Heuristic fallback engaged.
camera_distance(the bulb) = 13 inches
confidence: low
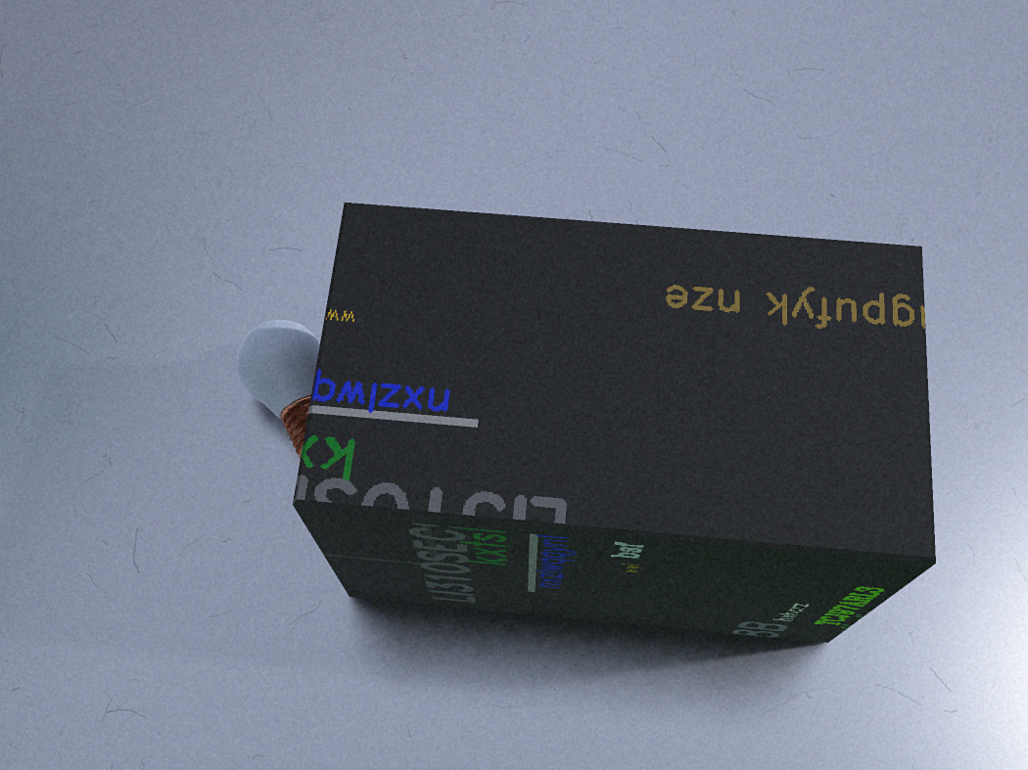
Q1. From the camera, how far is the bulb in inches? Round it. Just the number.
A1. 11

